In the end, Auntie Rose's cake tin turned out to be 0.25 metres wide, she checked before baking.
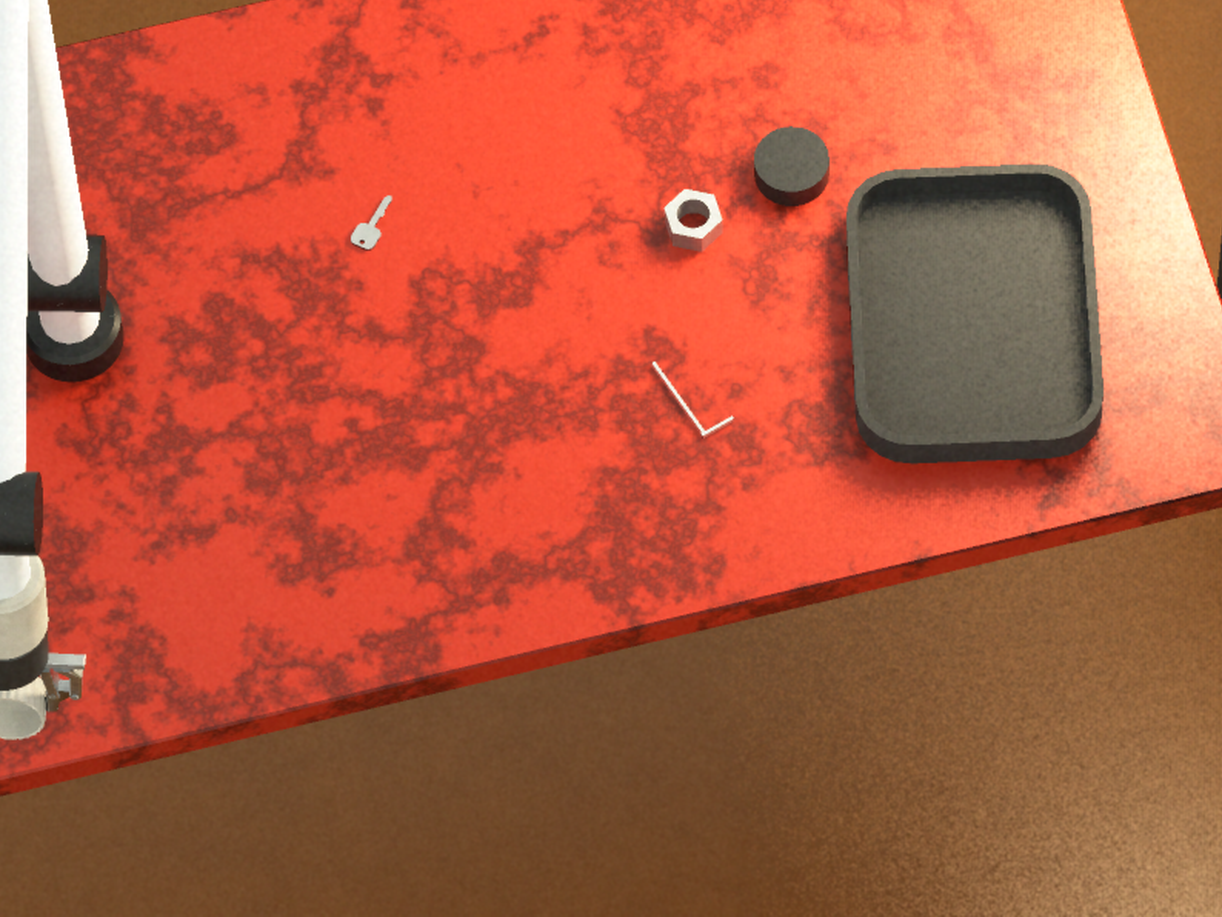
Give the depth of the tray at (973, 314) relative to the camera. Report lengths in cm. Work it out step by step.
Actual size ~ 18.2 cm
Endpoints: (851, 319), (1097, 307)
Size in the image = sqrt((1097 - 851)**2 + (319 - 307)**2) = 246 px
Focal length ~ 7410 px
Depth = focal length * actual size / size in the image = 7410 * 18.2 / 246 = 548.2 cm
